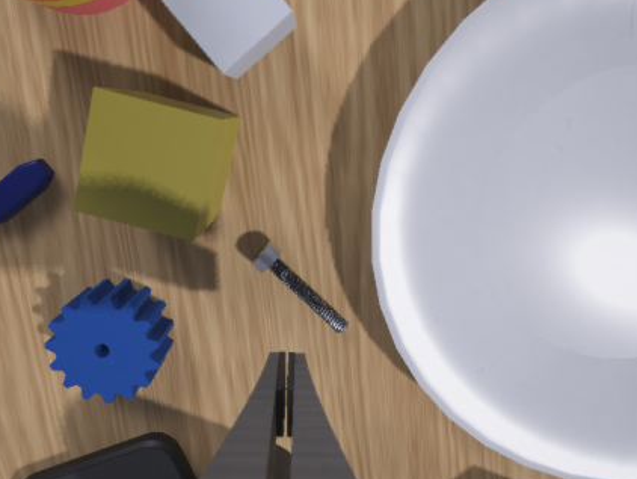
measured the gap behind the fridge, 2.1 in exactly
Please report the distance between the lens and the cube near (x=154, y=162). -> 5.3 in
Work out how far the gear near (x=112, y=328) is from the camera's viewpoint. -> 6.6 in
